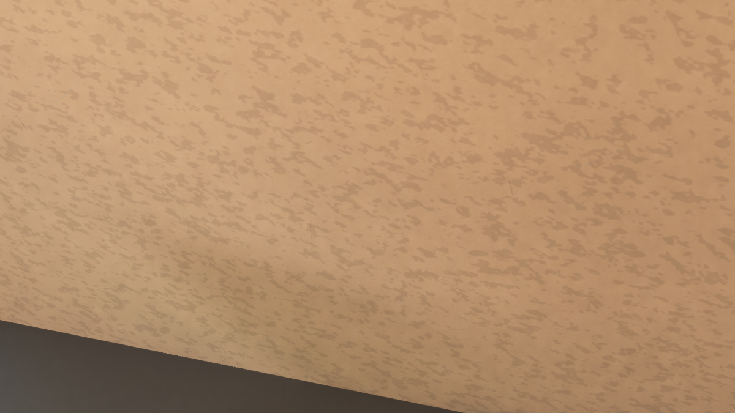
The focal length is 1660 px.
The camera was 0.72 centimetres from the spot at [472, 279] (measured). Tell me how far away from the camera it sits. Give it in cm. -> About 39.6 centimetres, going by the photo. Is 0.72 centimetres a typo?
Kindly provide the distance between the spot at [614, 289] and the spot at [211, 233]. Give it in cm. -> 10.9 centimetres
